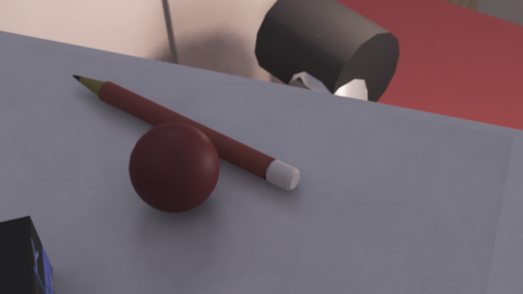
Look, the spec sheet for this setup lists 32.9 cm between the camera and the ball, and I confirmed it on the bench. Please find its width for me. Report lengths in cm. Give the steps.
Distance from the camera = 32.9 cm (your figure)
Opposite edges: (142, 135), (206, 199)
Span in the image = √((206 − 142)² + (199 − 135)²) = 91 px
Focal length ≈ 820 px
True span = distance from the camera × span in the image ÷ focal length = 32.9 × 91 ÷ 820 = 3.7 cm
